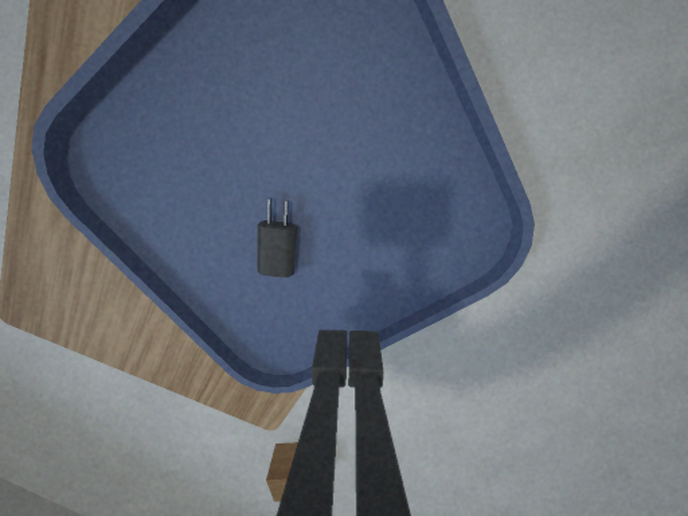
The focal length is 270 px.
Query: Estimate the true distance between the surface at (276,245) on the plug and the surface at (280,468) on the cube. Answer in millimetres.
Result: 251
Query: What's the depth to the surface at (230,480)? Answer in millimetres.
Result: 344
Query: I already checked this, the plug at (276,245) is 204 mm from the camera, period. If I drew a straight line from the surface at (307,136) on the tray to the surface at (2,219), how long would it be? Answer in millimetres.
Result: 266
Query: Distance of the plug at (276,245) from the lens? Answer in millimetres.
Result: 204
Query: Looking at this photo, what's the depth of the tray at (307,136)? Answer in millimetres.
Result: 192
